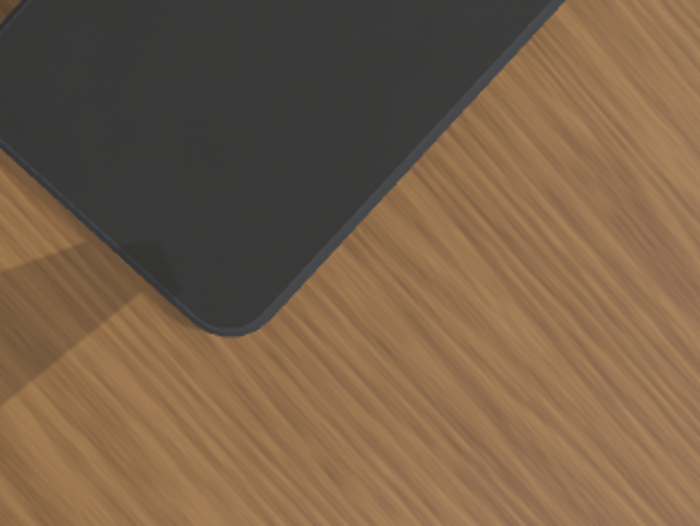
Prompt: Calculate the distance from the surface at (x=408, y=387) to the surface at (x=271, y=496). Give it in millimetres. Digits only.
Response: 36

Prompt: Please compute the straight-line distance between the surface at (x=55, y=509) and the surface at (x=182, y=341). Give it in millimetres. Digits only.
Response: 44

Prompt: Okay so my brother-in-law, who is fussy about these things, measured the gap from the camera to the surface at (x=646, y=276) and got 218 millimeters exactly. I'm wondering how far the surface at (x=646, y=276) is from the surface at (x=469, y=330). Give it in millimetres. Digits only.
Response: 35

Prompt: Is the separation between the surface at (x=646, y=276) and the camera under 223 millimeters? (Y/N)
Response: Y.

